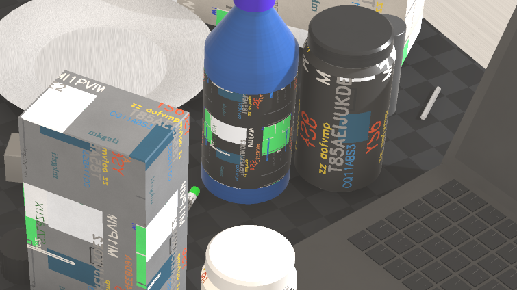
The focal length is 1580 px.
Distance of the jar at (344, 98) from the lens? Its depth is about 1.148 meters.
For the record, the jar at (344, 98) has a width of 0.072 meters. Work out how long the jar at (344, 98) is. 0.153 meters end to end.
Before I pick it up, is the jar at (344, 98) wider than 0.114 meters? no
